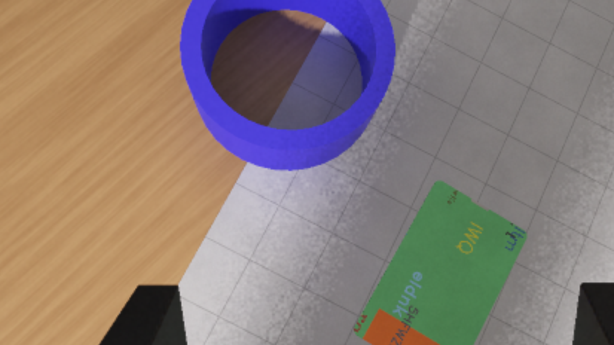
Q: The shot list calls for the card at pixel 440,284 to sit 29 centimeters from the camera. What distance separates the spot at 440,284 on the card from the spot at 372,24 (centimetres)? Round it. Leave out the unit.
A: 13
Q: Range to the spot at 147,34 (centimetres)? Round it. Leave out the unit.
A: 34
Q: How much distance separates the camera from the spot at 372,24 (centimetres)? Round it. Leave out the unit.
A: 30
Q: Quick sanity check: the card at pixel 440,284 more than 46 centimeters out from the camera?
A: no
